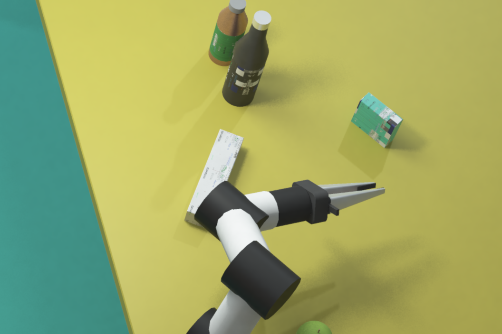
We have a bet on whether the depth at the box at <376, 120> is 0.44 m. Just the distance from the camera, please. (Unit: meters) 2.71
